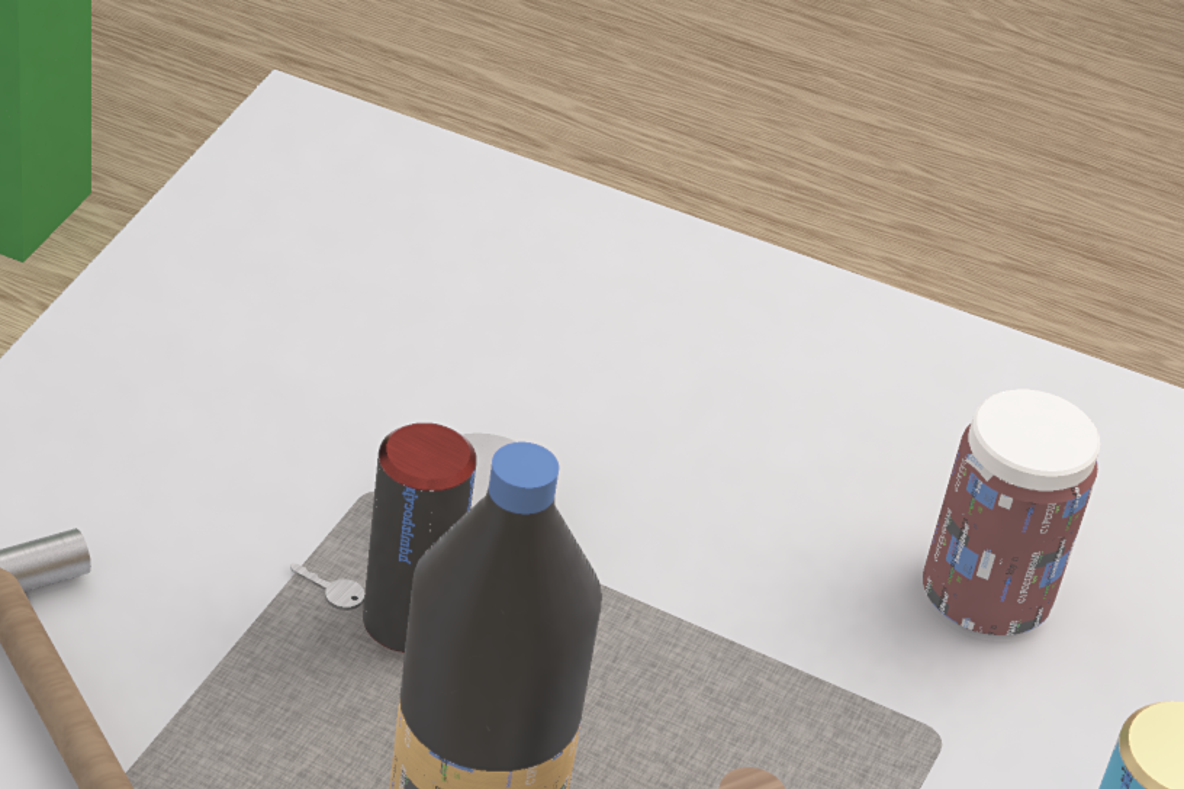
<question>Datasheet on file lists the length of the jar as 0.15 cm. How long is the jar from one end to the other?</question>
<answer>0.15 cm can't be right. It looks like about 0.15 m.</answer>
